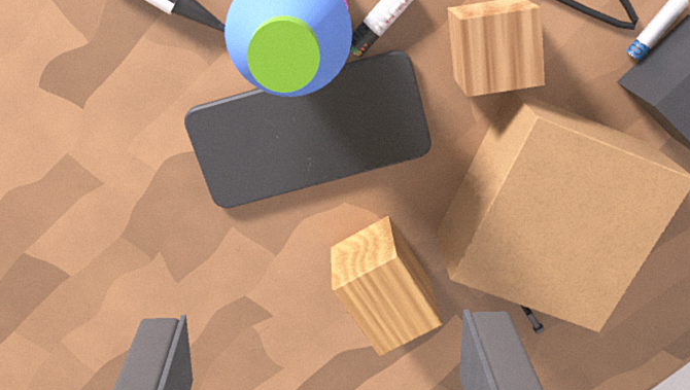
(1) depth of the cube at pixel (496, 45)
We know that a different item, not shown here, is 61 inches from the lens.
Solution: 16.3 inches.
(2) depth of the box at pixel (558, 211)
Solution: 17.1 inches.
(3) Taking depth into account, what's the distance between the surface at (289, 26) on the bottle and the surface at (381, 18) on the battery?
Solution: 6.2 inches.
